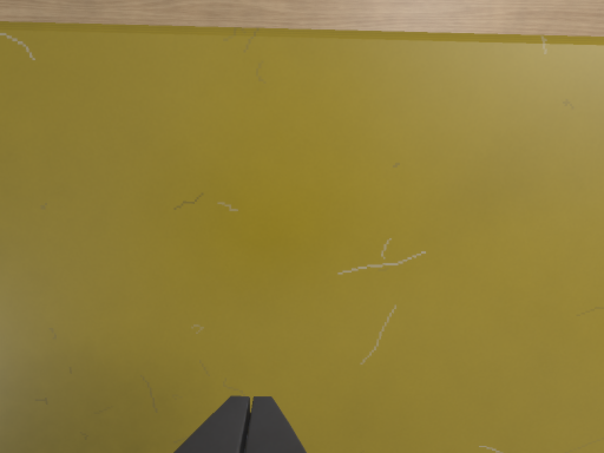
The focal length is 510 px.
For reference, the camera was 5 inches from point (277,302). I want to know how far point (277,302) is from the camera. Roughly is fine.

5 inches

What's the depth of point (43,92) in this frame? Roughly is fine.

Around 4 inches

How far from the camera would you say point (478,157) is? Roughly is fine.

Around 5 inches

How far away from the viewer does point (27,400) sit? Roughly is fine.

Around 5 inches

